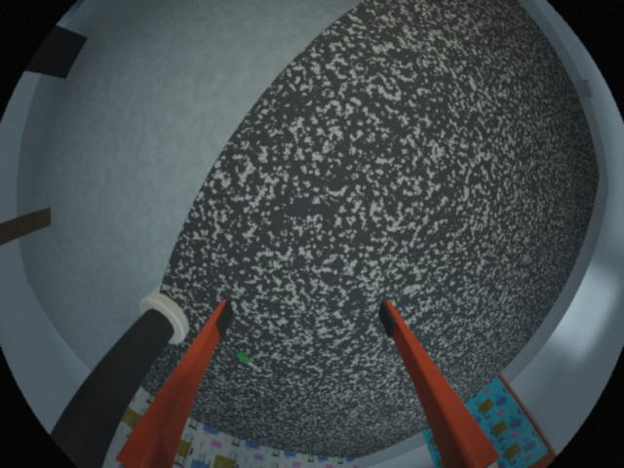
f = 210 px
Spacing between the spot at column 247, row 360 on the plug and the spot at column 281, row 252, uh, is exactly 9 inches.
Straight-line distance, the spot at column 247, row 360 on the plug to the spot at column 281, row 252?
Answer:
You said it's 9 inches.
